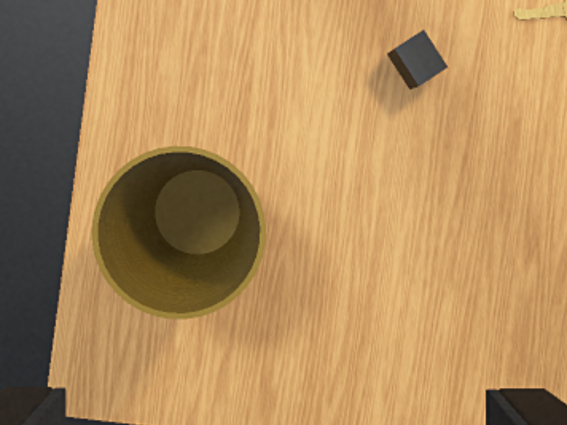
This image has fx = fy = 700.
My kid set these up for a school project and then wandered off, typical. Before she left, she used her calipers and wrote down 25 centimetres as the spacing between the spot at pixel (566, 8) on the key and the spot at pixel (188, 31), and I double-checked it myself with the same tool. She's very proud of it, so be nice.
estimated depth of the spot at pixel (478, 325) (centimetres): 48
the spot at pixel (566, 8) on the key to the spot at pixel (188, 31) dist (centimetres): 25
